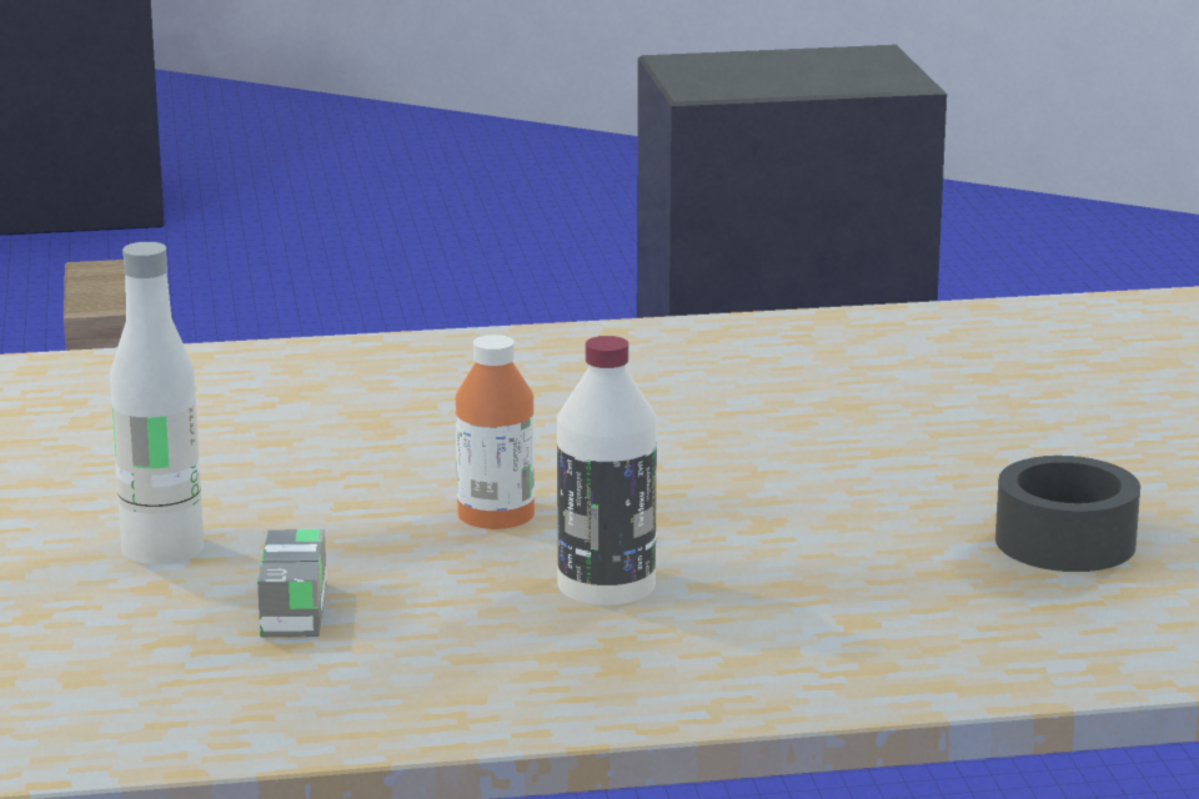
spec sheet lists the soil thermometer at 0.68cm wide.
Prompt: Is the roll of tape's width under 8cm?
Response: no

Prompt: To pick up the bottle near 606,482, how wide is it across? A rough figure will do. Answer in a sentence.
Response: It's about 7cm across.

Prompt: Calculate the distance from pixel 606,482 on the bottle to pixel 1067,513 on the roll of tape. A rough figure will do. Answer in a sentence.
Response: That's roughly 34cm.

